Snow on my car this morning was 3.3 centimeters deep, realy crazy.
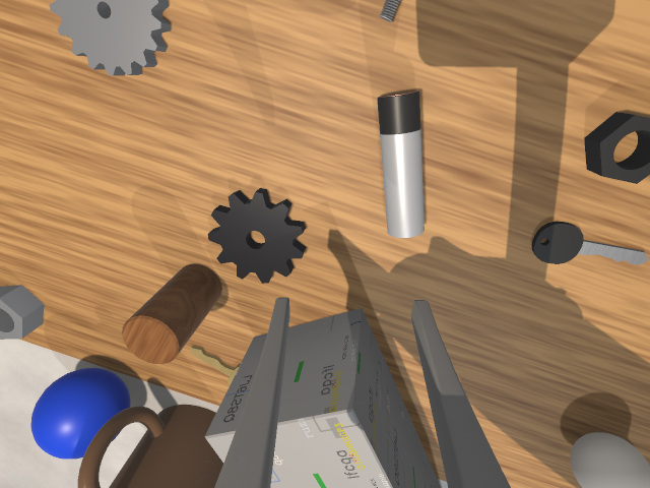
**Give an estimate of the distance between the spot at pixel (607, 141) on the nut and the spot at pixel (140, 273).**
Roughly 25.5 centimeters

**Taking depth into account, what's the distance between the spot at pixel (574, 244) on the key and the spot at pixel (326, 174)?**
Roughly 12.8 centimeters

